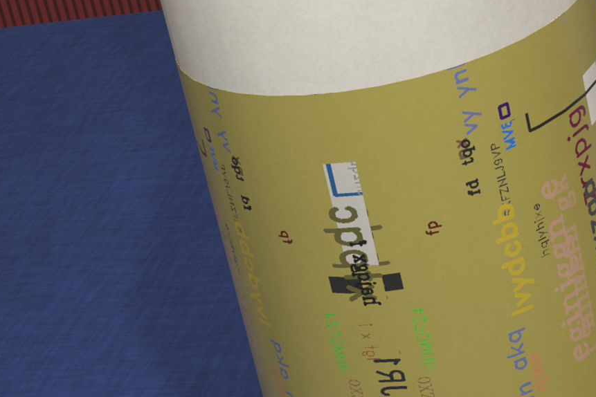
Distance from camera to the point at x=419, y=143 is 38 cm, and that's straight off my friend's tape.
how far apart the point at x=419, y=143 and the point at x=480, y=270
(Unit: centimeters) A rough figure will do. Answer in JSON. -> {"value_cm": 3}
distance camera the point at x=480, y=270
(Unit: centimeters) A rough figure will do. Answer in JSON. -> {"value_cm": 39}
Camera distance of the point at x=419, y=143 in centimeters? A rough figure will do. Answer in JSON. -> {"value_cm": 38}
